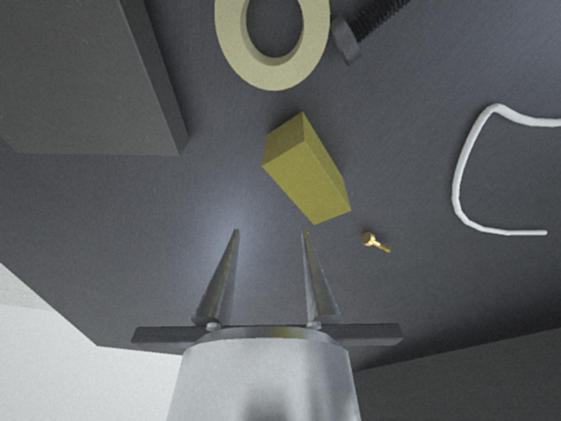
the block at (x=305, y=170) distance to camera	14.2 cm
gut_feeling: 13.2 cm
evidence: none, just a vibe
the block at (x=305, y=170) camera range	14.2 cm
